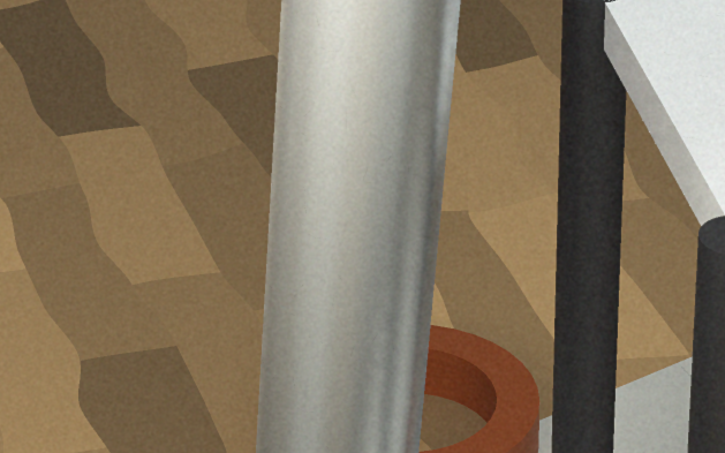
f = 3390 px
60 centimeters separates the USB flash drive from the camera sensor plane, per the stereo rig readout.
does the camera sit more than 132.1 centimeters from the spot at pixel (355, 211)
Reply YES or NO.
NO.
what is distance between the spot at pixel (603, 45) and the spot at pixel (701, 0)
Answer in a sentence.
The segment joining the spot at pixel (603, 45) and the spot at pixel (701, 0) has a length of 3.5 centimeters.
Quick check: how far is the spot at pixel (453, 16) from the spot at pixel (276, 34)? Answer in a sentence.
The distance from the spot at pixel (453, 16) to the spot at pixel (276, 34) is 85.2 centimeters.
